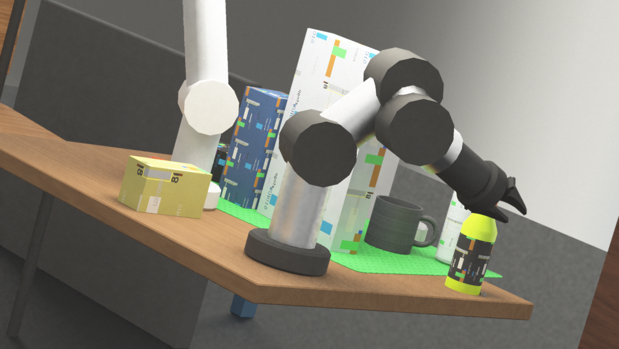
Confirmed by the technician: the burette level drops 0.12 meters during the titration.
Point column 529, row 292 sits 6.65 meters from the camera.
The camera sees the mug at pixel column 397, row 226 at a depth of 3.05 meters.
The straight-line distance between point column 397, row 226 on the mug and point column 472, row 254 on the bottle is 0.2 meters.
